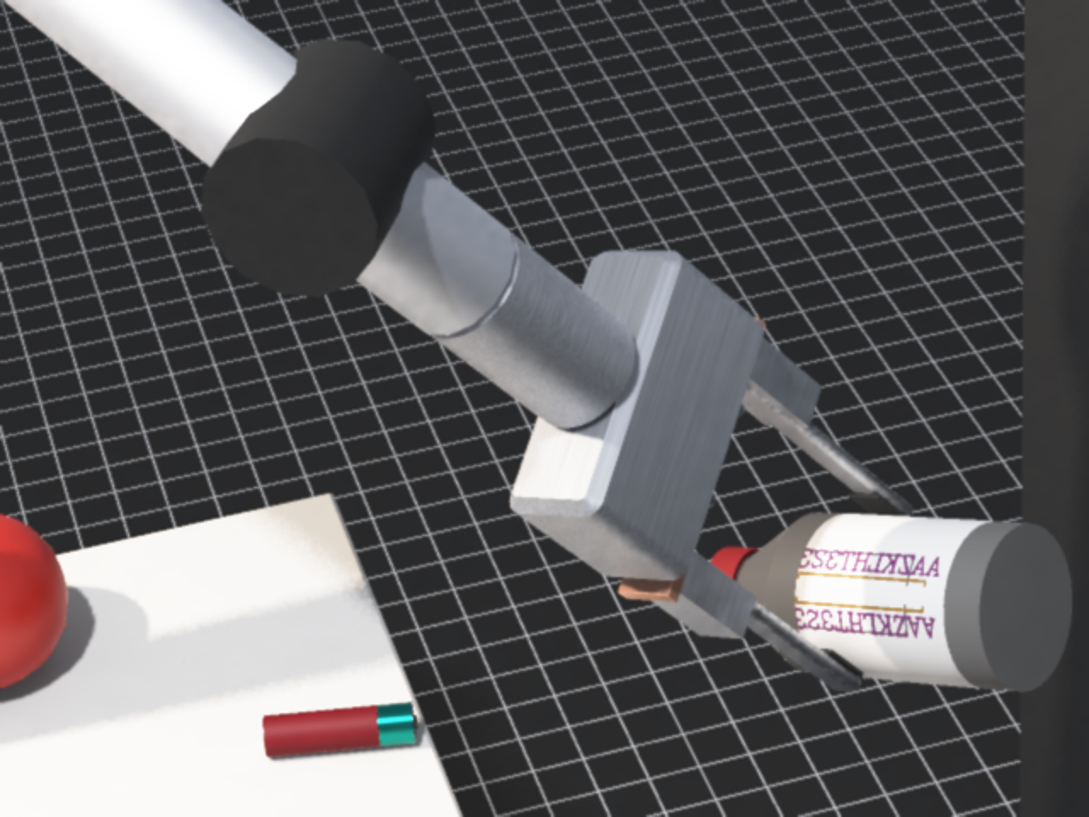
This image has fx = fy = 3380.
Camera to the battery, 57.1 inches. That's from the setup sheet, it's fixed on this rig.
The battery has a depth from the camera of 57.1 inches.
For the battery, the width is 0.7 inches.
